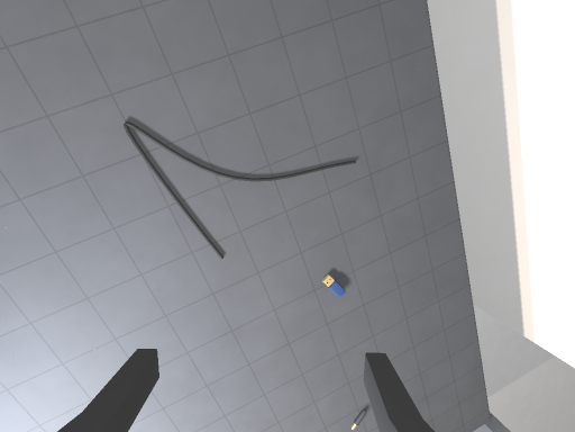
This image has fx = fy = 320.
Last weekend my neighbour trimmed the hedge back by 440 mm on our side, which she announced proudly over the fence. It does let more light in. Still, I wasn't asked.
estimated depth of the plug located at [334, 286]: 418 mm.
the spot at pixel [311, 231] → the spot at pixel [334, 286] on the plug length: 82 mm.
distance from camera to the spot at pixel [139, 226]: 337 mm.
